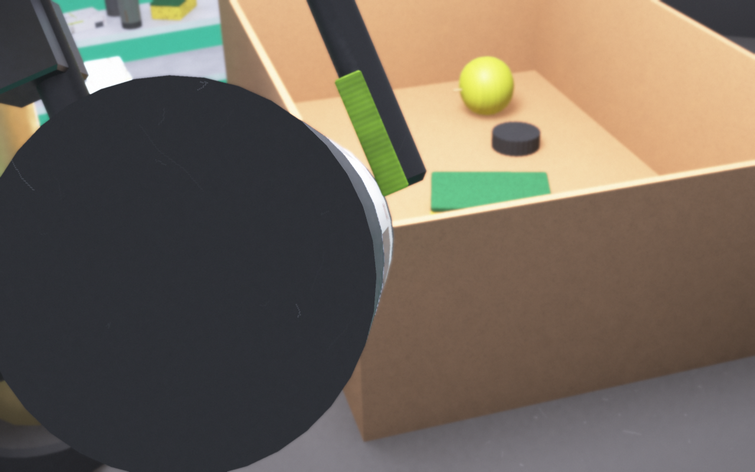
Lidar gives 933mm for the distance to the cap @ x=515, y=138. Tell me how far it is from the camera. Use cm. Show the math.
Depth ≈ 93.3 cm (from the question)
Answer: 93.3 cm
